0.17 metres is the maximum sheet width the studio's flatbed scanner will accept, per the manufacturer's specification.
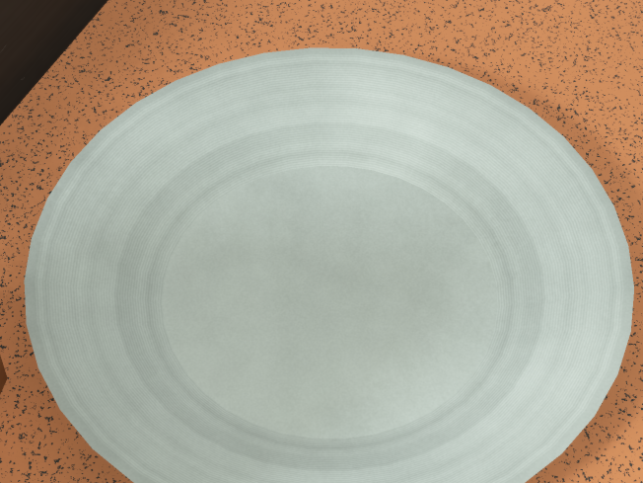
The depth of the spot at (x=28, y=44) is 0.51 metres.
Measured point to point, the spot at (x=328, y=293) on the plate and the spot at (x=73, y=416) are 0.09 metres apart.
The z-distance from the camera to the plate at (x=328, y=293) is 0.46 metres.
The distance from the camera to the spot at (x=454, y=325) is 0.46 metres.
